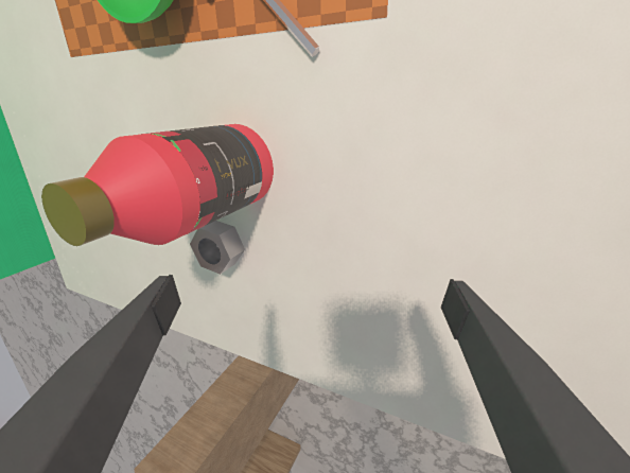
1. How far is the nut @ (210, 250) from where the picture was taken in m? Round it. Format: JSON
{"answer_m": 0.29}
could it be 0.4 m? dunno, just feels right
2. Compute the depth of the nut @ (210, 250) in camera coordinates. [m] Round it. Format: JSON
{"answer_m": 0.29}
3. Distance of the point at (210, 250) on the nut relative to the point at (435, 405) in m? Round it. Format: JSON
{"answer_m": 0.23}
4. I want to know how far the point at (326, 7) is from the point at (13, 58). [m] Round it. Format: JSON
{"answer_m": 0.35}
